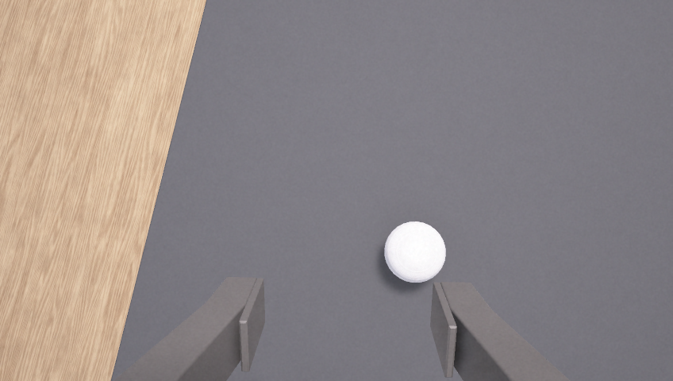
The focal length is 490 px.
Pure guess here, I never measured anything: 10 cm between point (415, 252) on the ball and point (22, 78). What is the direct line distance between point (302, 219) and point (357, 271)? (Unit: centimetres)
7.6
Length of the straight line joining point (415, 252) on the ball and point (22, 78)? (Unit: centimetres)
147.7
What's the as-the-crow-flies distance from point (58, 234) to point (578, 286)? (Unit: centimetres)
136.2
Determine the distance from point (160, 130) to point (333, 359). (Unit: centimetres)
109.8
